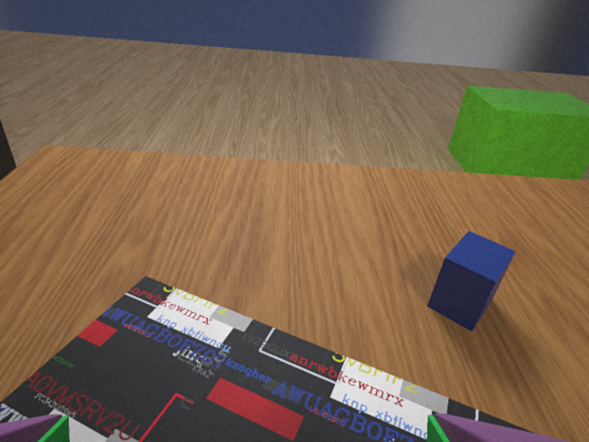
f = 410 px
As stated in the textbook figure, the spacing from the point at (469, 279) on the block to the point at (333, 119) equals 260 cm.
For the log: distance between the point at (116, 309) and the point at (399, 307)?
I get 19.7 cm.
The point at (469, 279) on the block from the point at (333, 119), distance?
I get 260 cm.
